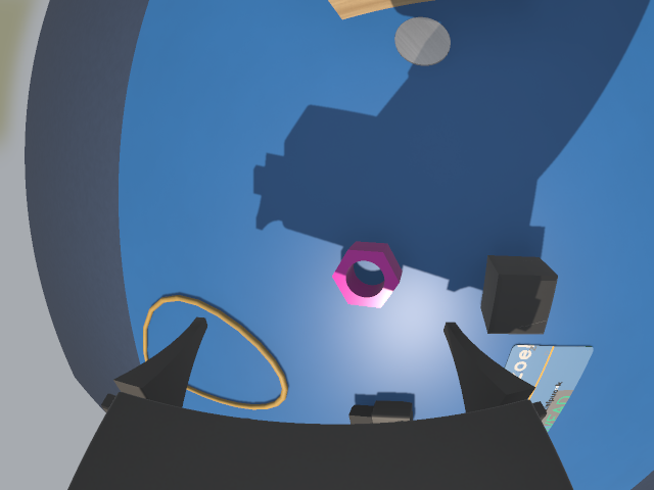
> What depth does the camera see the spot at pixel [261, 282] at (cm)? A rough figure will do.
16 cm
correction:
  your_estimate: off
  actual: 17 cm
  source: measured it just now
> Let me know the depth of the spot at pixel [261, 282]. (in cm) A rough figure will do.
17 cm
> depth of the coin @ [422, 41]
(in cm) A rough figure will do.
10 cm
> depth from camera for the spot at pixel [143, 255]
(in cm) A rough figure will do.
21 cm
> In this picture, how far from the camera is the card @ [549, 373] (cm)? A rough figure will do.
12 cm
